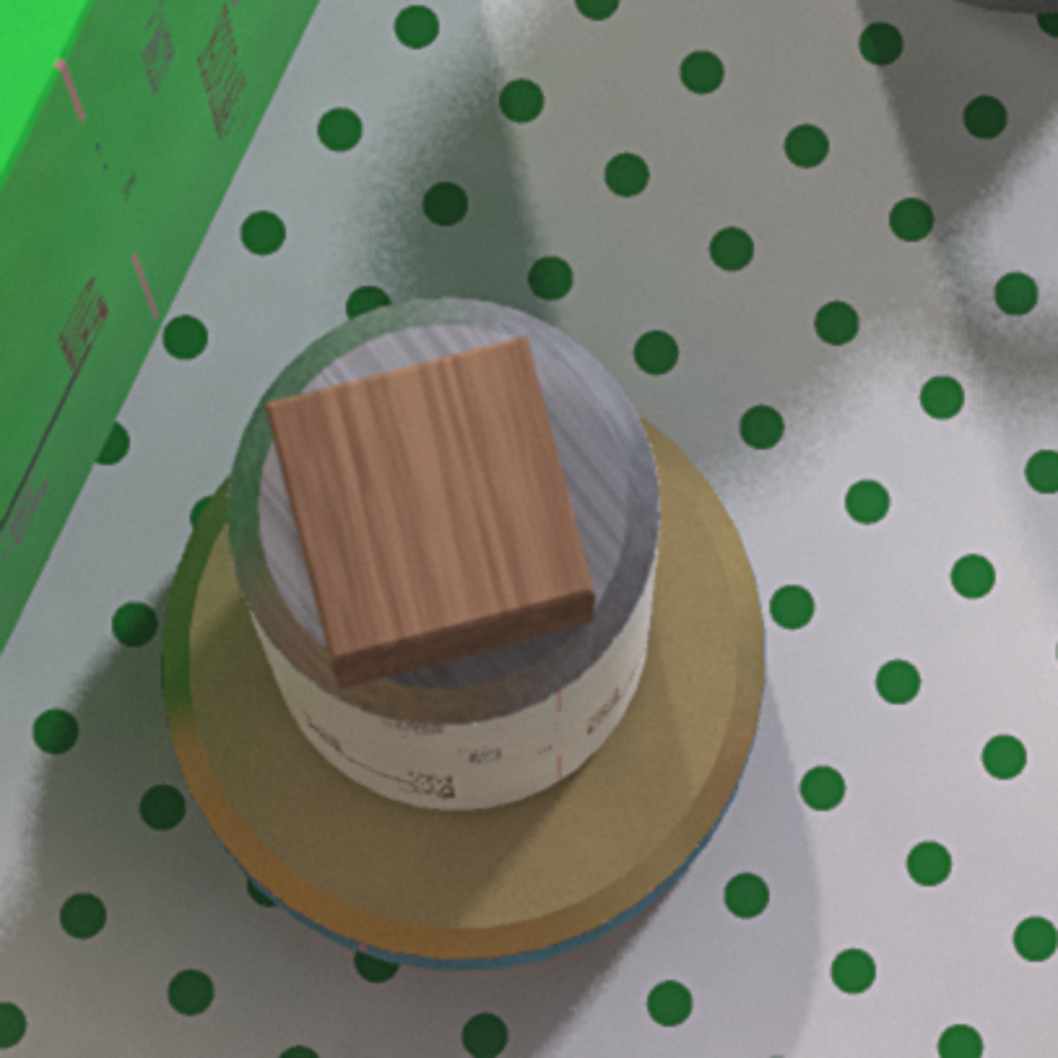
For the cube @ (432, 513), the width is 31 millimeters.
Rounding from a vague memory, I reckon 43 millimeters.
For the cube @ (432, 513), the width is 31 millimeters.
